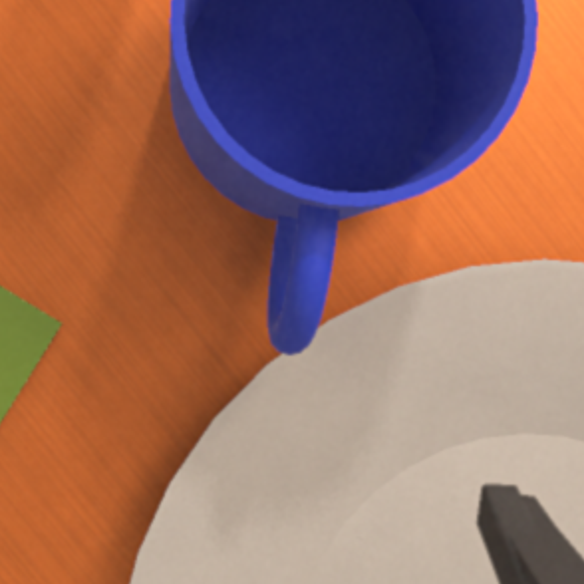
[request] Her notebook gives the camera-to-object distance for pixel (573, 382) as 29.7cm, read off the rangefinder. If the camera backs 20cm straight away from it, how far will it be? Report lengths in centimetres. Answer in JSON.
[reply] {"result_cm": 49.7}
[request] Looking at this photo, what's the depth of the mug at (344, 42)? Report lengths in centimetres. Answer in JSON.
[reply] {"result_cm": 29.2}
